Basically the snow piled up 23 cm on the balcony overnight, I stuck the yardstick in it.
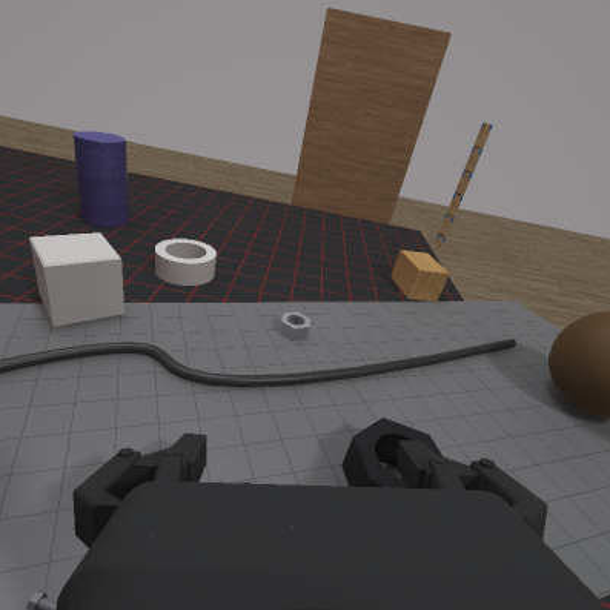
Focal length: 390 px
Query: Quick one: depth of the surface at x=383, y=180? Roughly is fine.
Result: 151 cm
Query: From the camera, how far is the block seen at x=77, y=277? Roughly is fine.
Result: 22 cm
